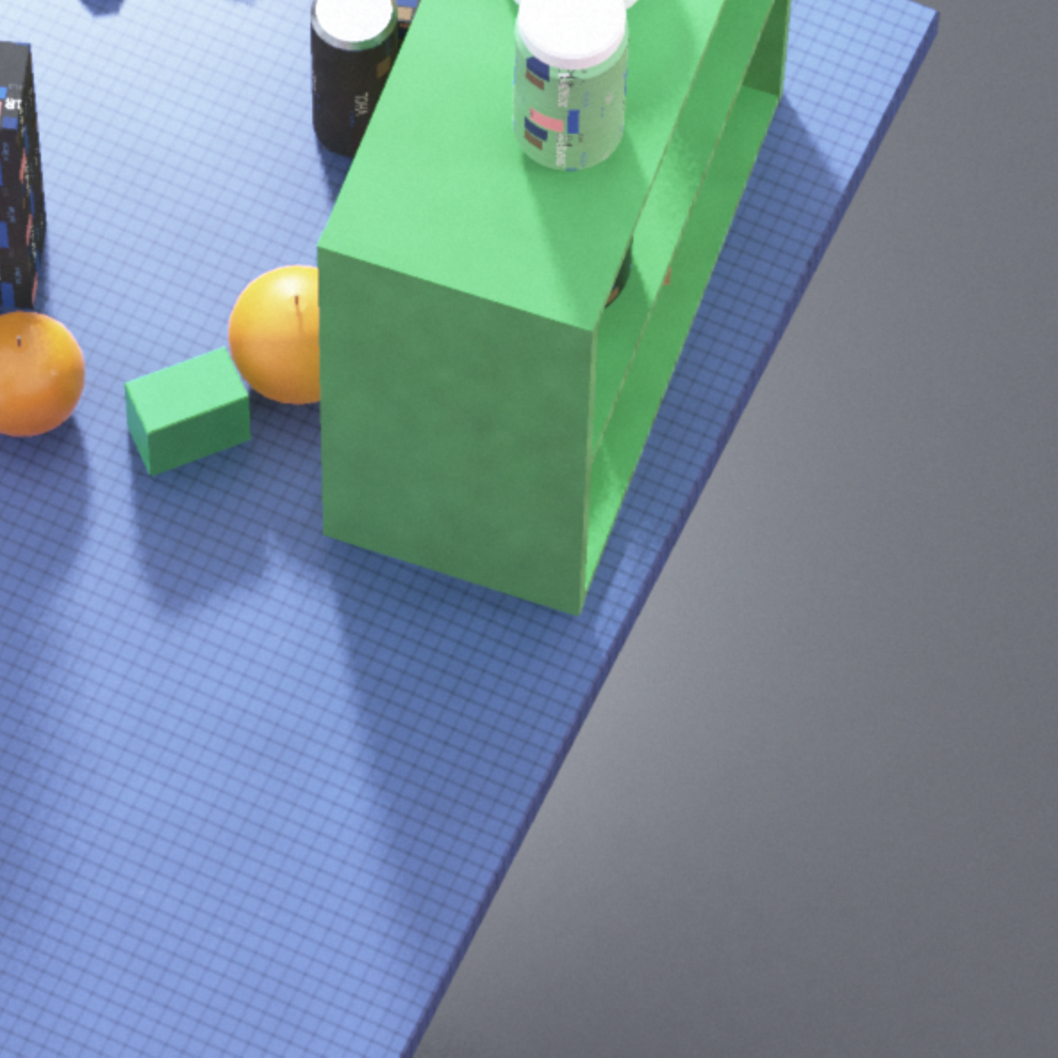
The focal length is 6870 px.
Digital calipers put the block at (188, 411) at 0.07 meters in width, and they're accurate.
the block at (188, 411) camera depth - 3.95 meters.
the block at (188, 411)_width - 0.07 meters.
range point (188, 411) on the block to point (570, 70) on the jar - 0.44 meters.
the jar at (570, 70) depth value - 3.61 meters.
